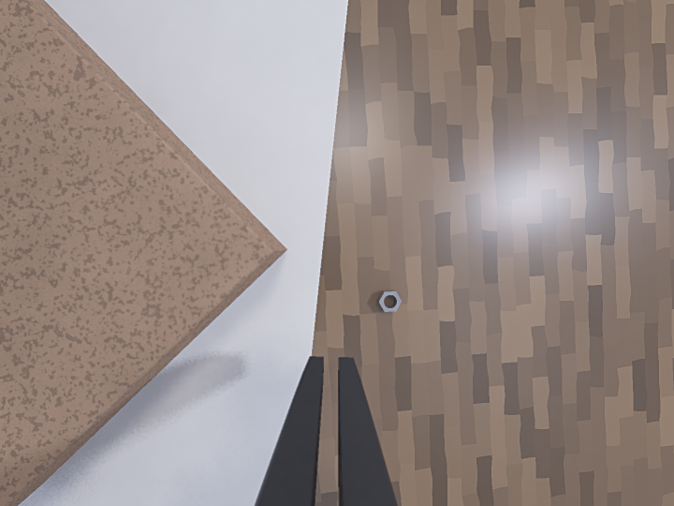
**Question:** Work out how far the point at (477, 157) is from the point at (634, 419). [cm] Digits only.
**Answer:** 22

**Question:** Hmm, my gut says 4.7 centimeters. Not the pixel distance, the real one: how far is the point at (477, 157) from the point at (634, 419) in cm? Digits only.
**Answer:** 22

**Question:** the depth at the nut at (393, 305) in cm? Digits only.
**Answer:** 18.3

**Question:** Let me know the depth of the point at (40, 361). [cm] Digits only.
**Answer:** 10.7

